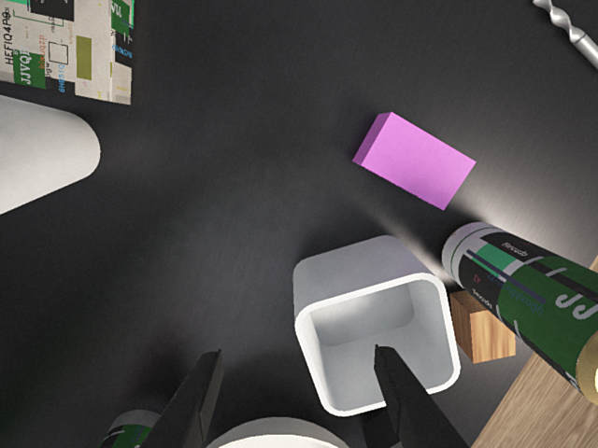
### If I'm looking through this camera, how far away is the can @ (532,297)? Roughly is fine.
~17 cm

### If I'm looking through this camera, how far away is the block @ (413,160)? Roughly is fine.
~21 cm

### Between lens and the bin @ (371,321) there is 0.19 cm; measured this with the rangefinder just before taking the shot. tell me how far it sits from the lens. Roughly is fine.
I think there's been a mix-up: it looks like 27 cm, not 0.19 cm.

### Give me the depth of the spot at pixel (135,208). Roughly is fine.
~24 cm

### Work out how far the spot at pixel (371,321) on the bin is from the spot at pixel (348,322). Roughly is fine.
~2 cm

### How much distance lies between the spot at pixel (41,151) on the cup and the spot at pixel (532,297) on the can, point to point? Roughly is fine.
~27 cm

